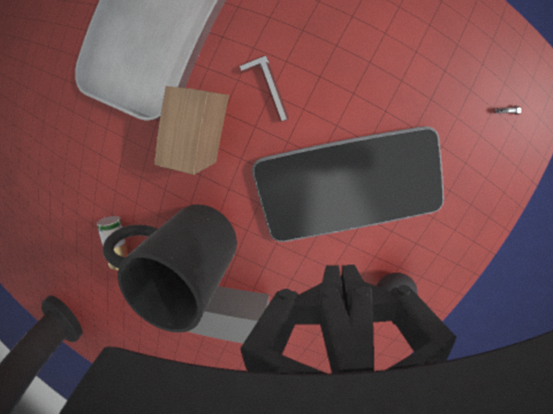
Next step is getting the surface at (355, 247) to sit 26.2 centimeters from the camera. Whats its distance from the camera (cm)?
Seen from the camera, the surface at (355, 247) lies at a depth of 23 centimeters.
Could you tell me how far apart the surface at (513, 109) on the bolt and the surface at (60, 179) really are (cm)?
From the surface at (513, 109) on the bolt to the surface at (60, 179) it is 47 centimeters.
